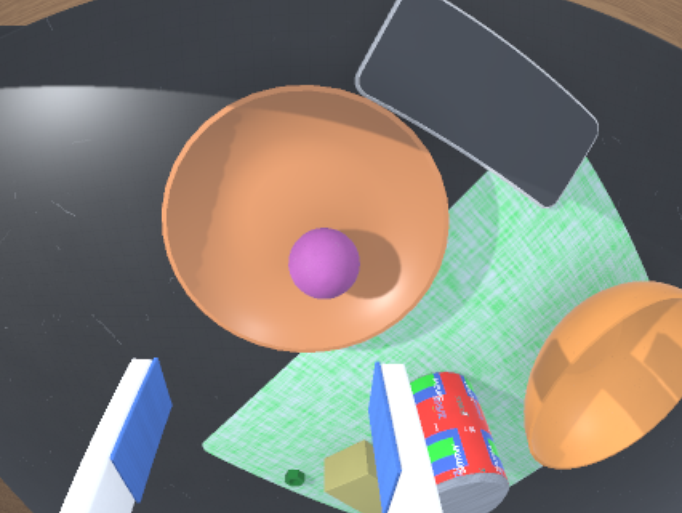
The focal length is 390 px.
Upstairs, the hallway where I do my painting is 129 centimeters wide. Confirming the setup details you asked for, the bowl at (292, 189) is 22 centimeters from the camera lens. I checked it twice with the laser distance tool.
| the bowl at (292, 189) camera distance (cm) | 22 |
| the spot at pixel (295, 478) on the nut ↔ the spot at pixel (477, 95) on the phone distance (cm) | 35.6 |
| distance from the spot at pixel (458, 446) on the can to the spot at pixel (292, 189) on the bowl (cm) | 18.9 |
